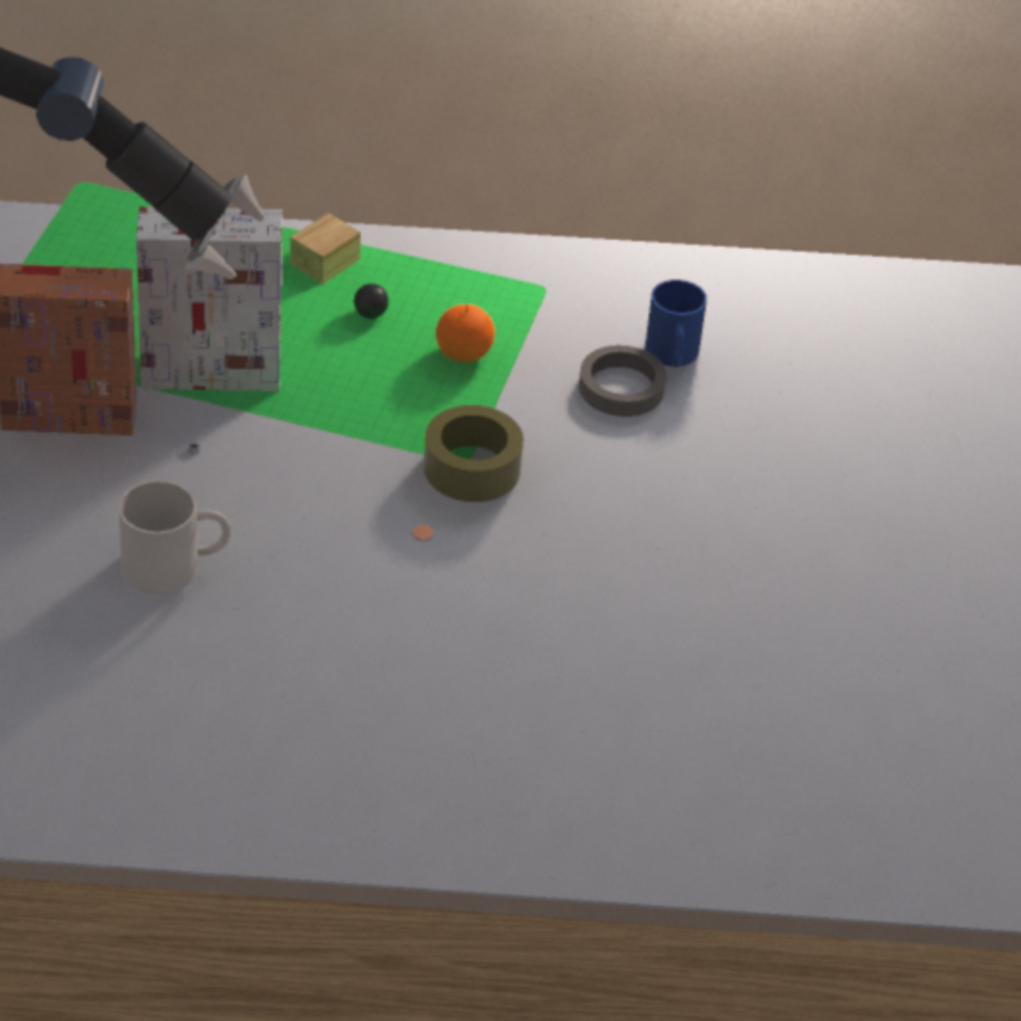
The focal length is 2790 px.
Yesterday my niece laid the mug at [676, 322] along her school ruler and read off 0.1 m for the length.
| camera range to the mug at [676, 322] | 3.16 m |
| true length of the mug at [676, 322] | 0.1 m |
